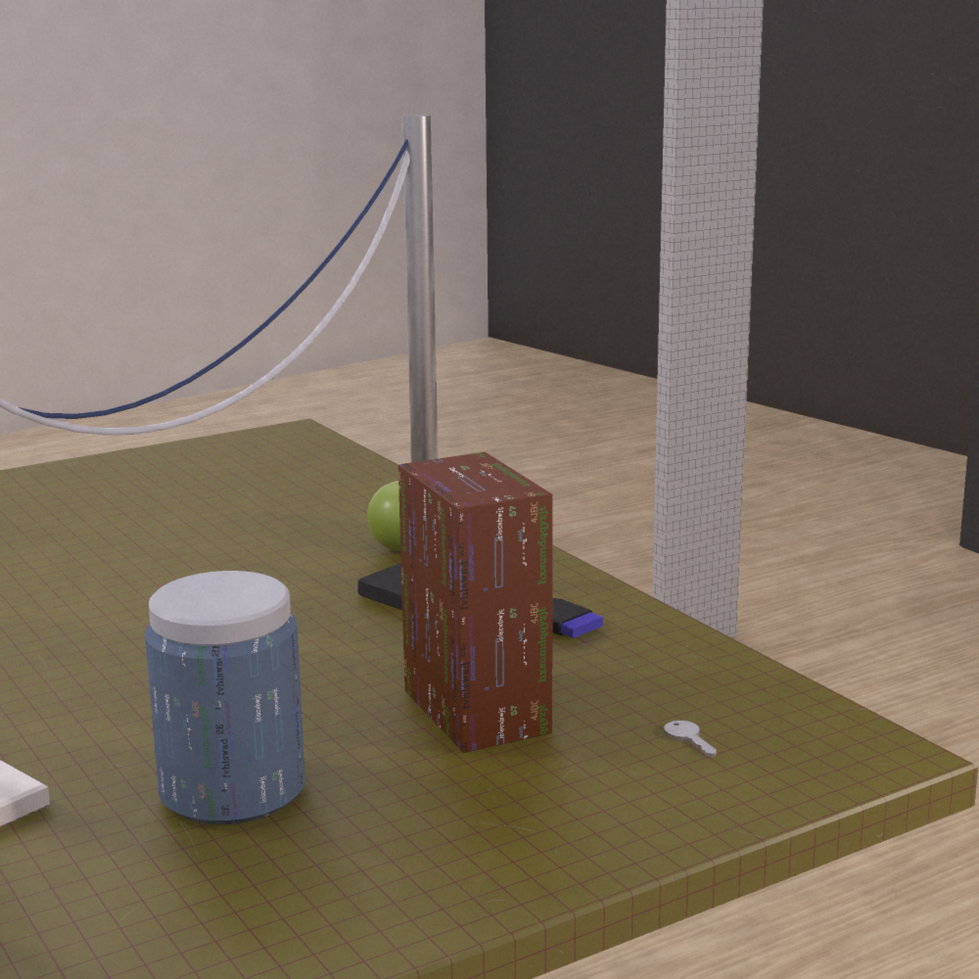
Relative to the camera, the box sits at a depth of 0.938 m.
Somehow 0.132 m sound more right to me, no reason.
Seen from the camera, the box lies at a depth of 0.938 m.
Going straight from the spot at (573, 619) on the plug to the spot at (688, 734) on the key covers 0.182 m.
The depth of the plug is 1.139 m.
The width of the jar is 0.083 m.
